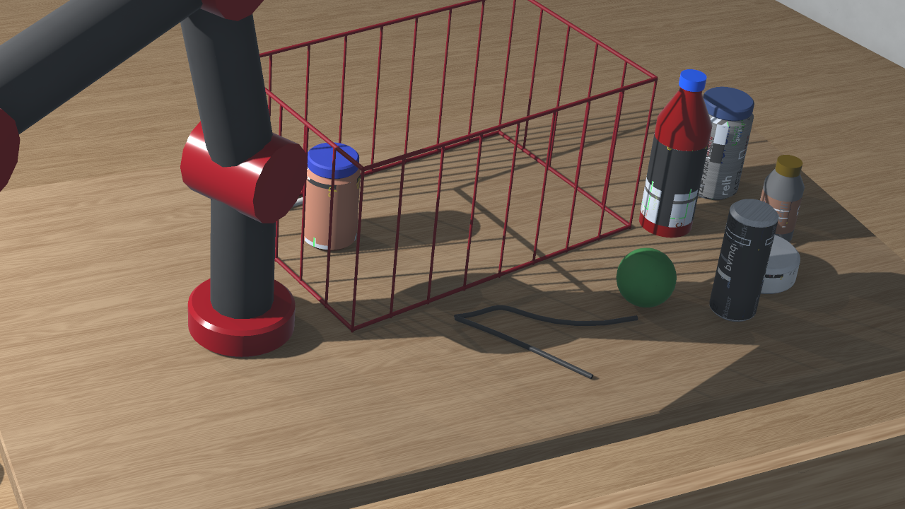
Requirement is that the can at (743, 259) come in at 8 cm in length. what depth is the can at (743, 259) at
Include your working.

Real span: about 14.0 cm
Opposite edges: (728, 320), (757, 200)
Apparent span = sqrt((757 - 728)^2 + (320 - 200)^2) = 123 px
Focal length: about 1630 px
Depth = focal length * real span / apparent span = 1630 * 14.0 / 123 = 185.5 cm
